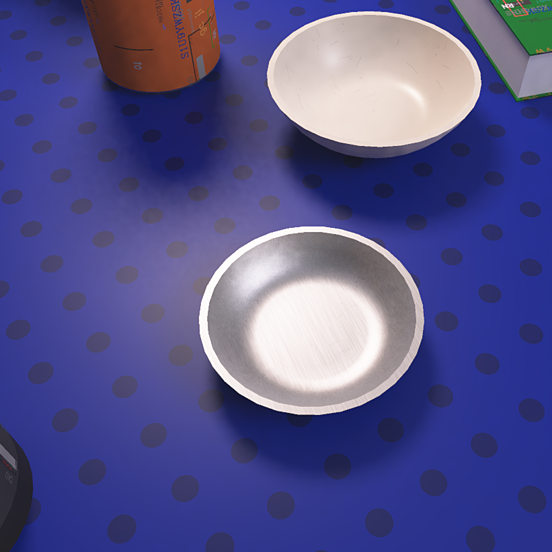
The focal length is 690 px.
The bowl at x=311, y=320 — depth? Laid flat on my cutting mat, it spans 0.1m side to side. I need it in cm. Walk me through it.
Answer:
Physical span ≈ 10.0 cm (your figure)
Edges: (199, 320), (423, 320)
Span in the image = 423 − 199 = 224 px
Depth = focal length × physical span ÷ span in the image = 690 × 10.0 ÷ 224 = 30.8 cm
